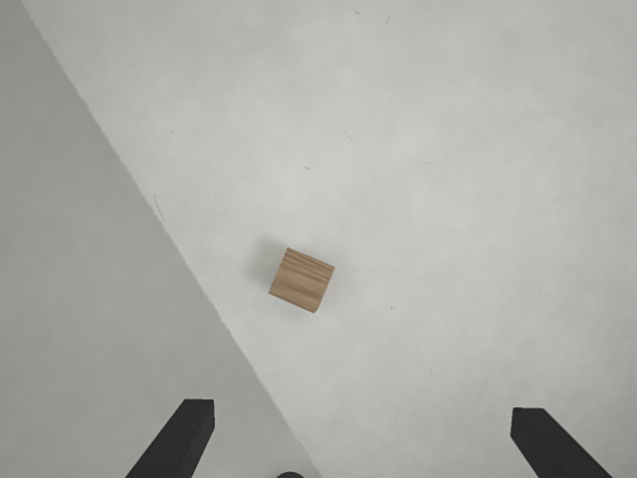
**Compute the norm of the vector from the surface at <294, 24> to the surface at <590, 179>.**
Roughly 0.218 m.

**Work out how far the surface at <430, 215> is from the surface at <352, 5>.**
Roughly 0.153 m.

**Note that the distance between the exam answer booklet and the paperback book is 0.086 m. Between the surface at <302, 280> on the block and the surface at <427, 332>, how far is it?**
Roughly 0.087 m.

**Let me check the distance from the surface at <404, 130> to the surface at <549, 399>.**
Roughly 0.187 m.

